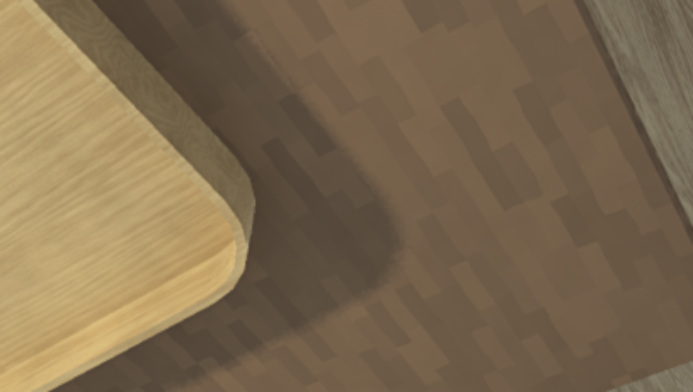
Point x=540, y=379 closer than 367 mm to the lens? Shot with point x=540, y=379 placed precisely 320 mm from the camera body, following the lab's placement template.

yes

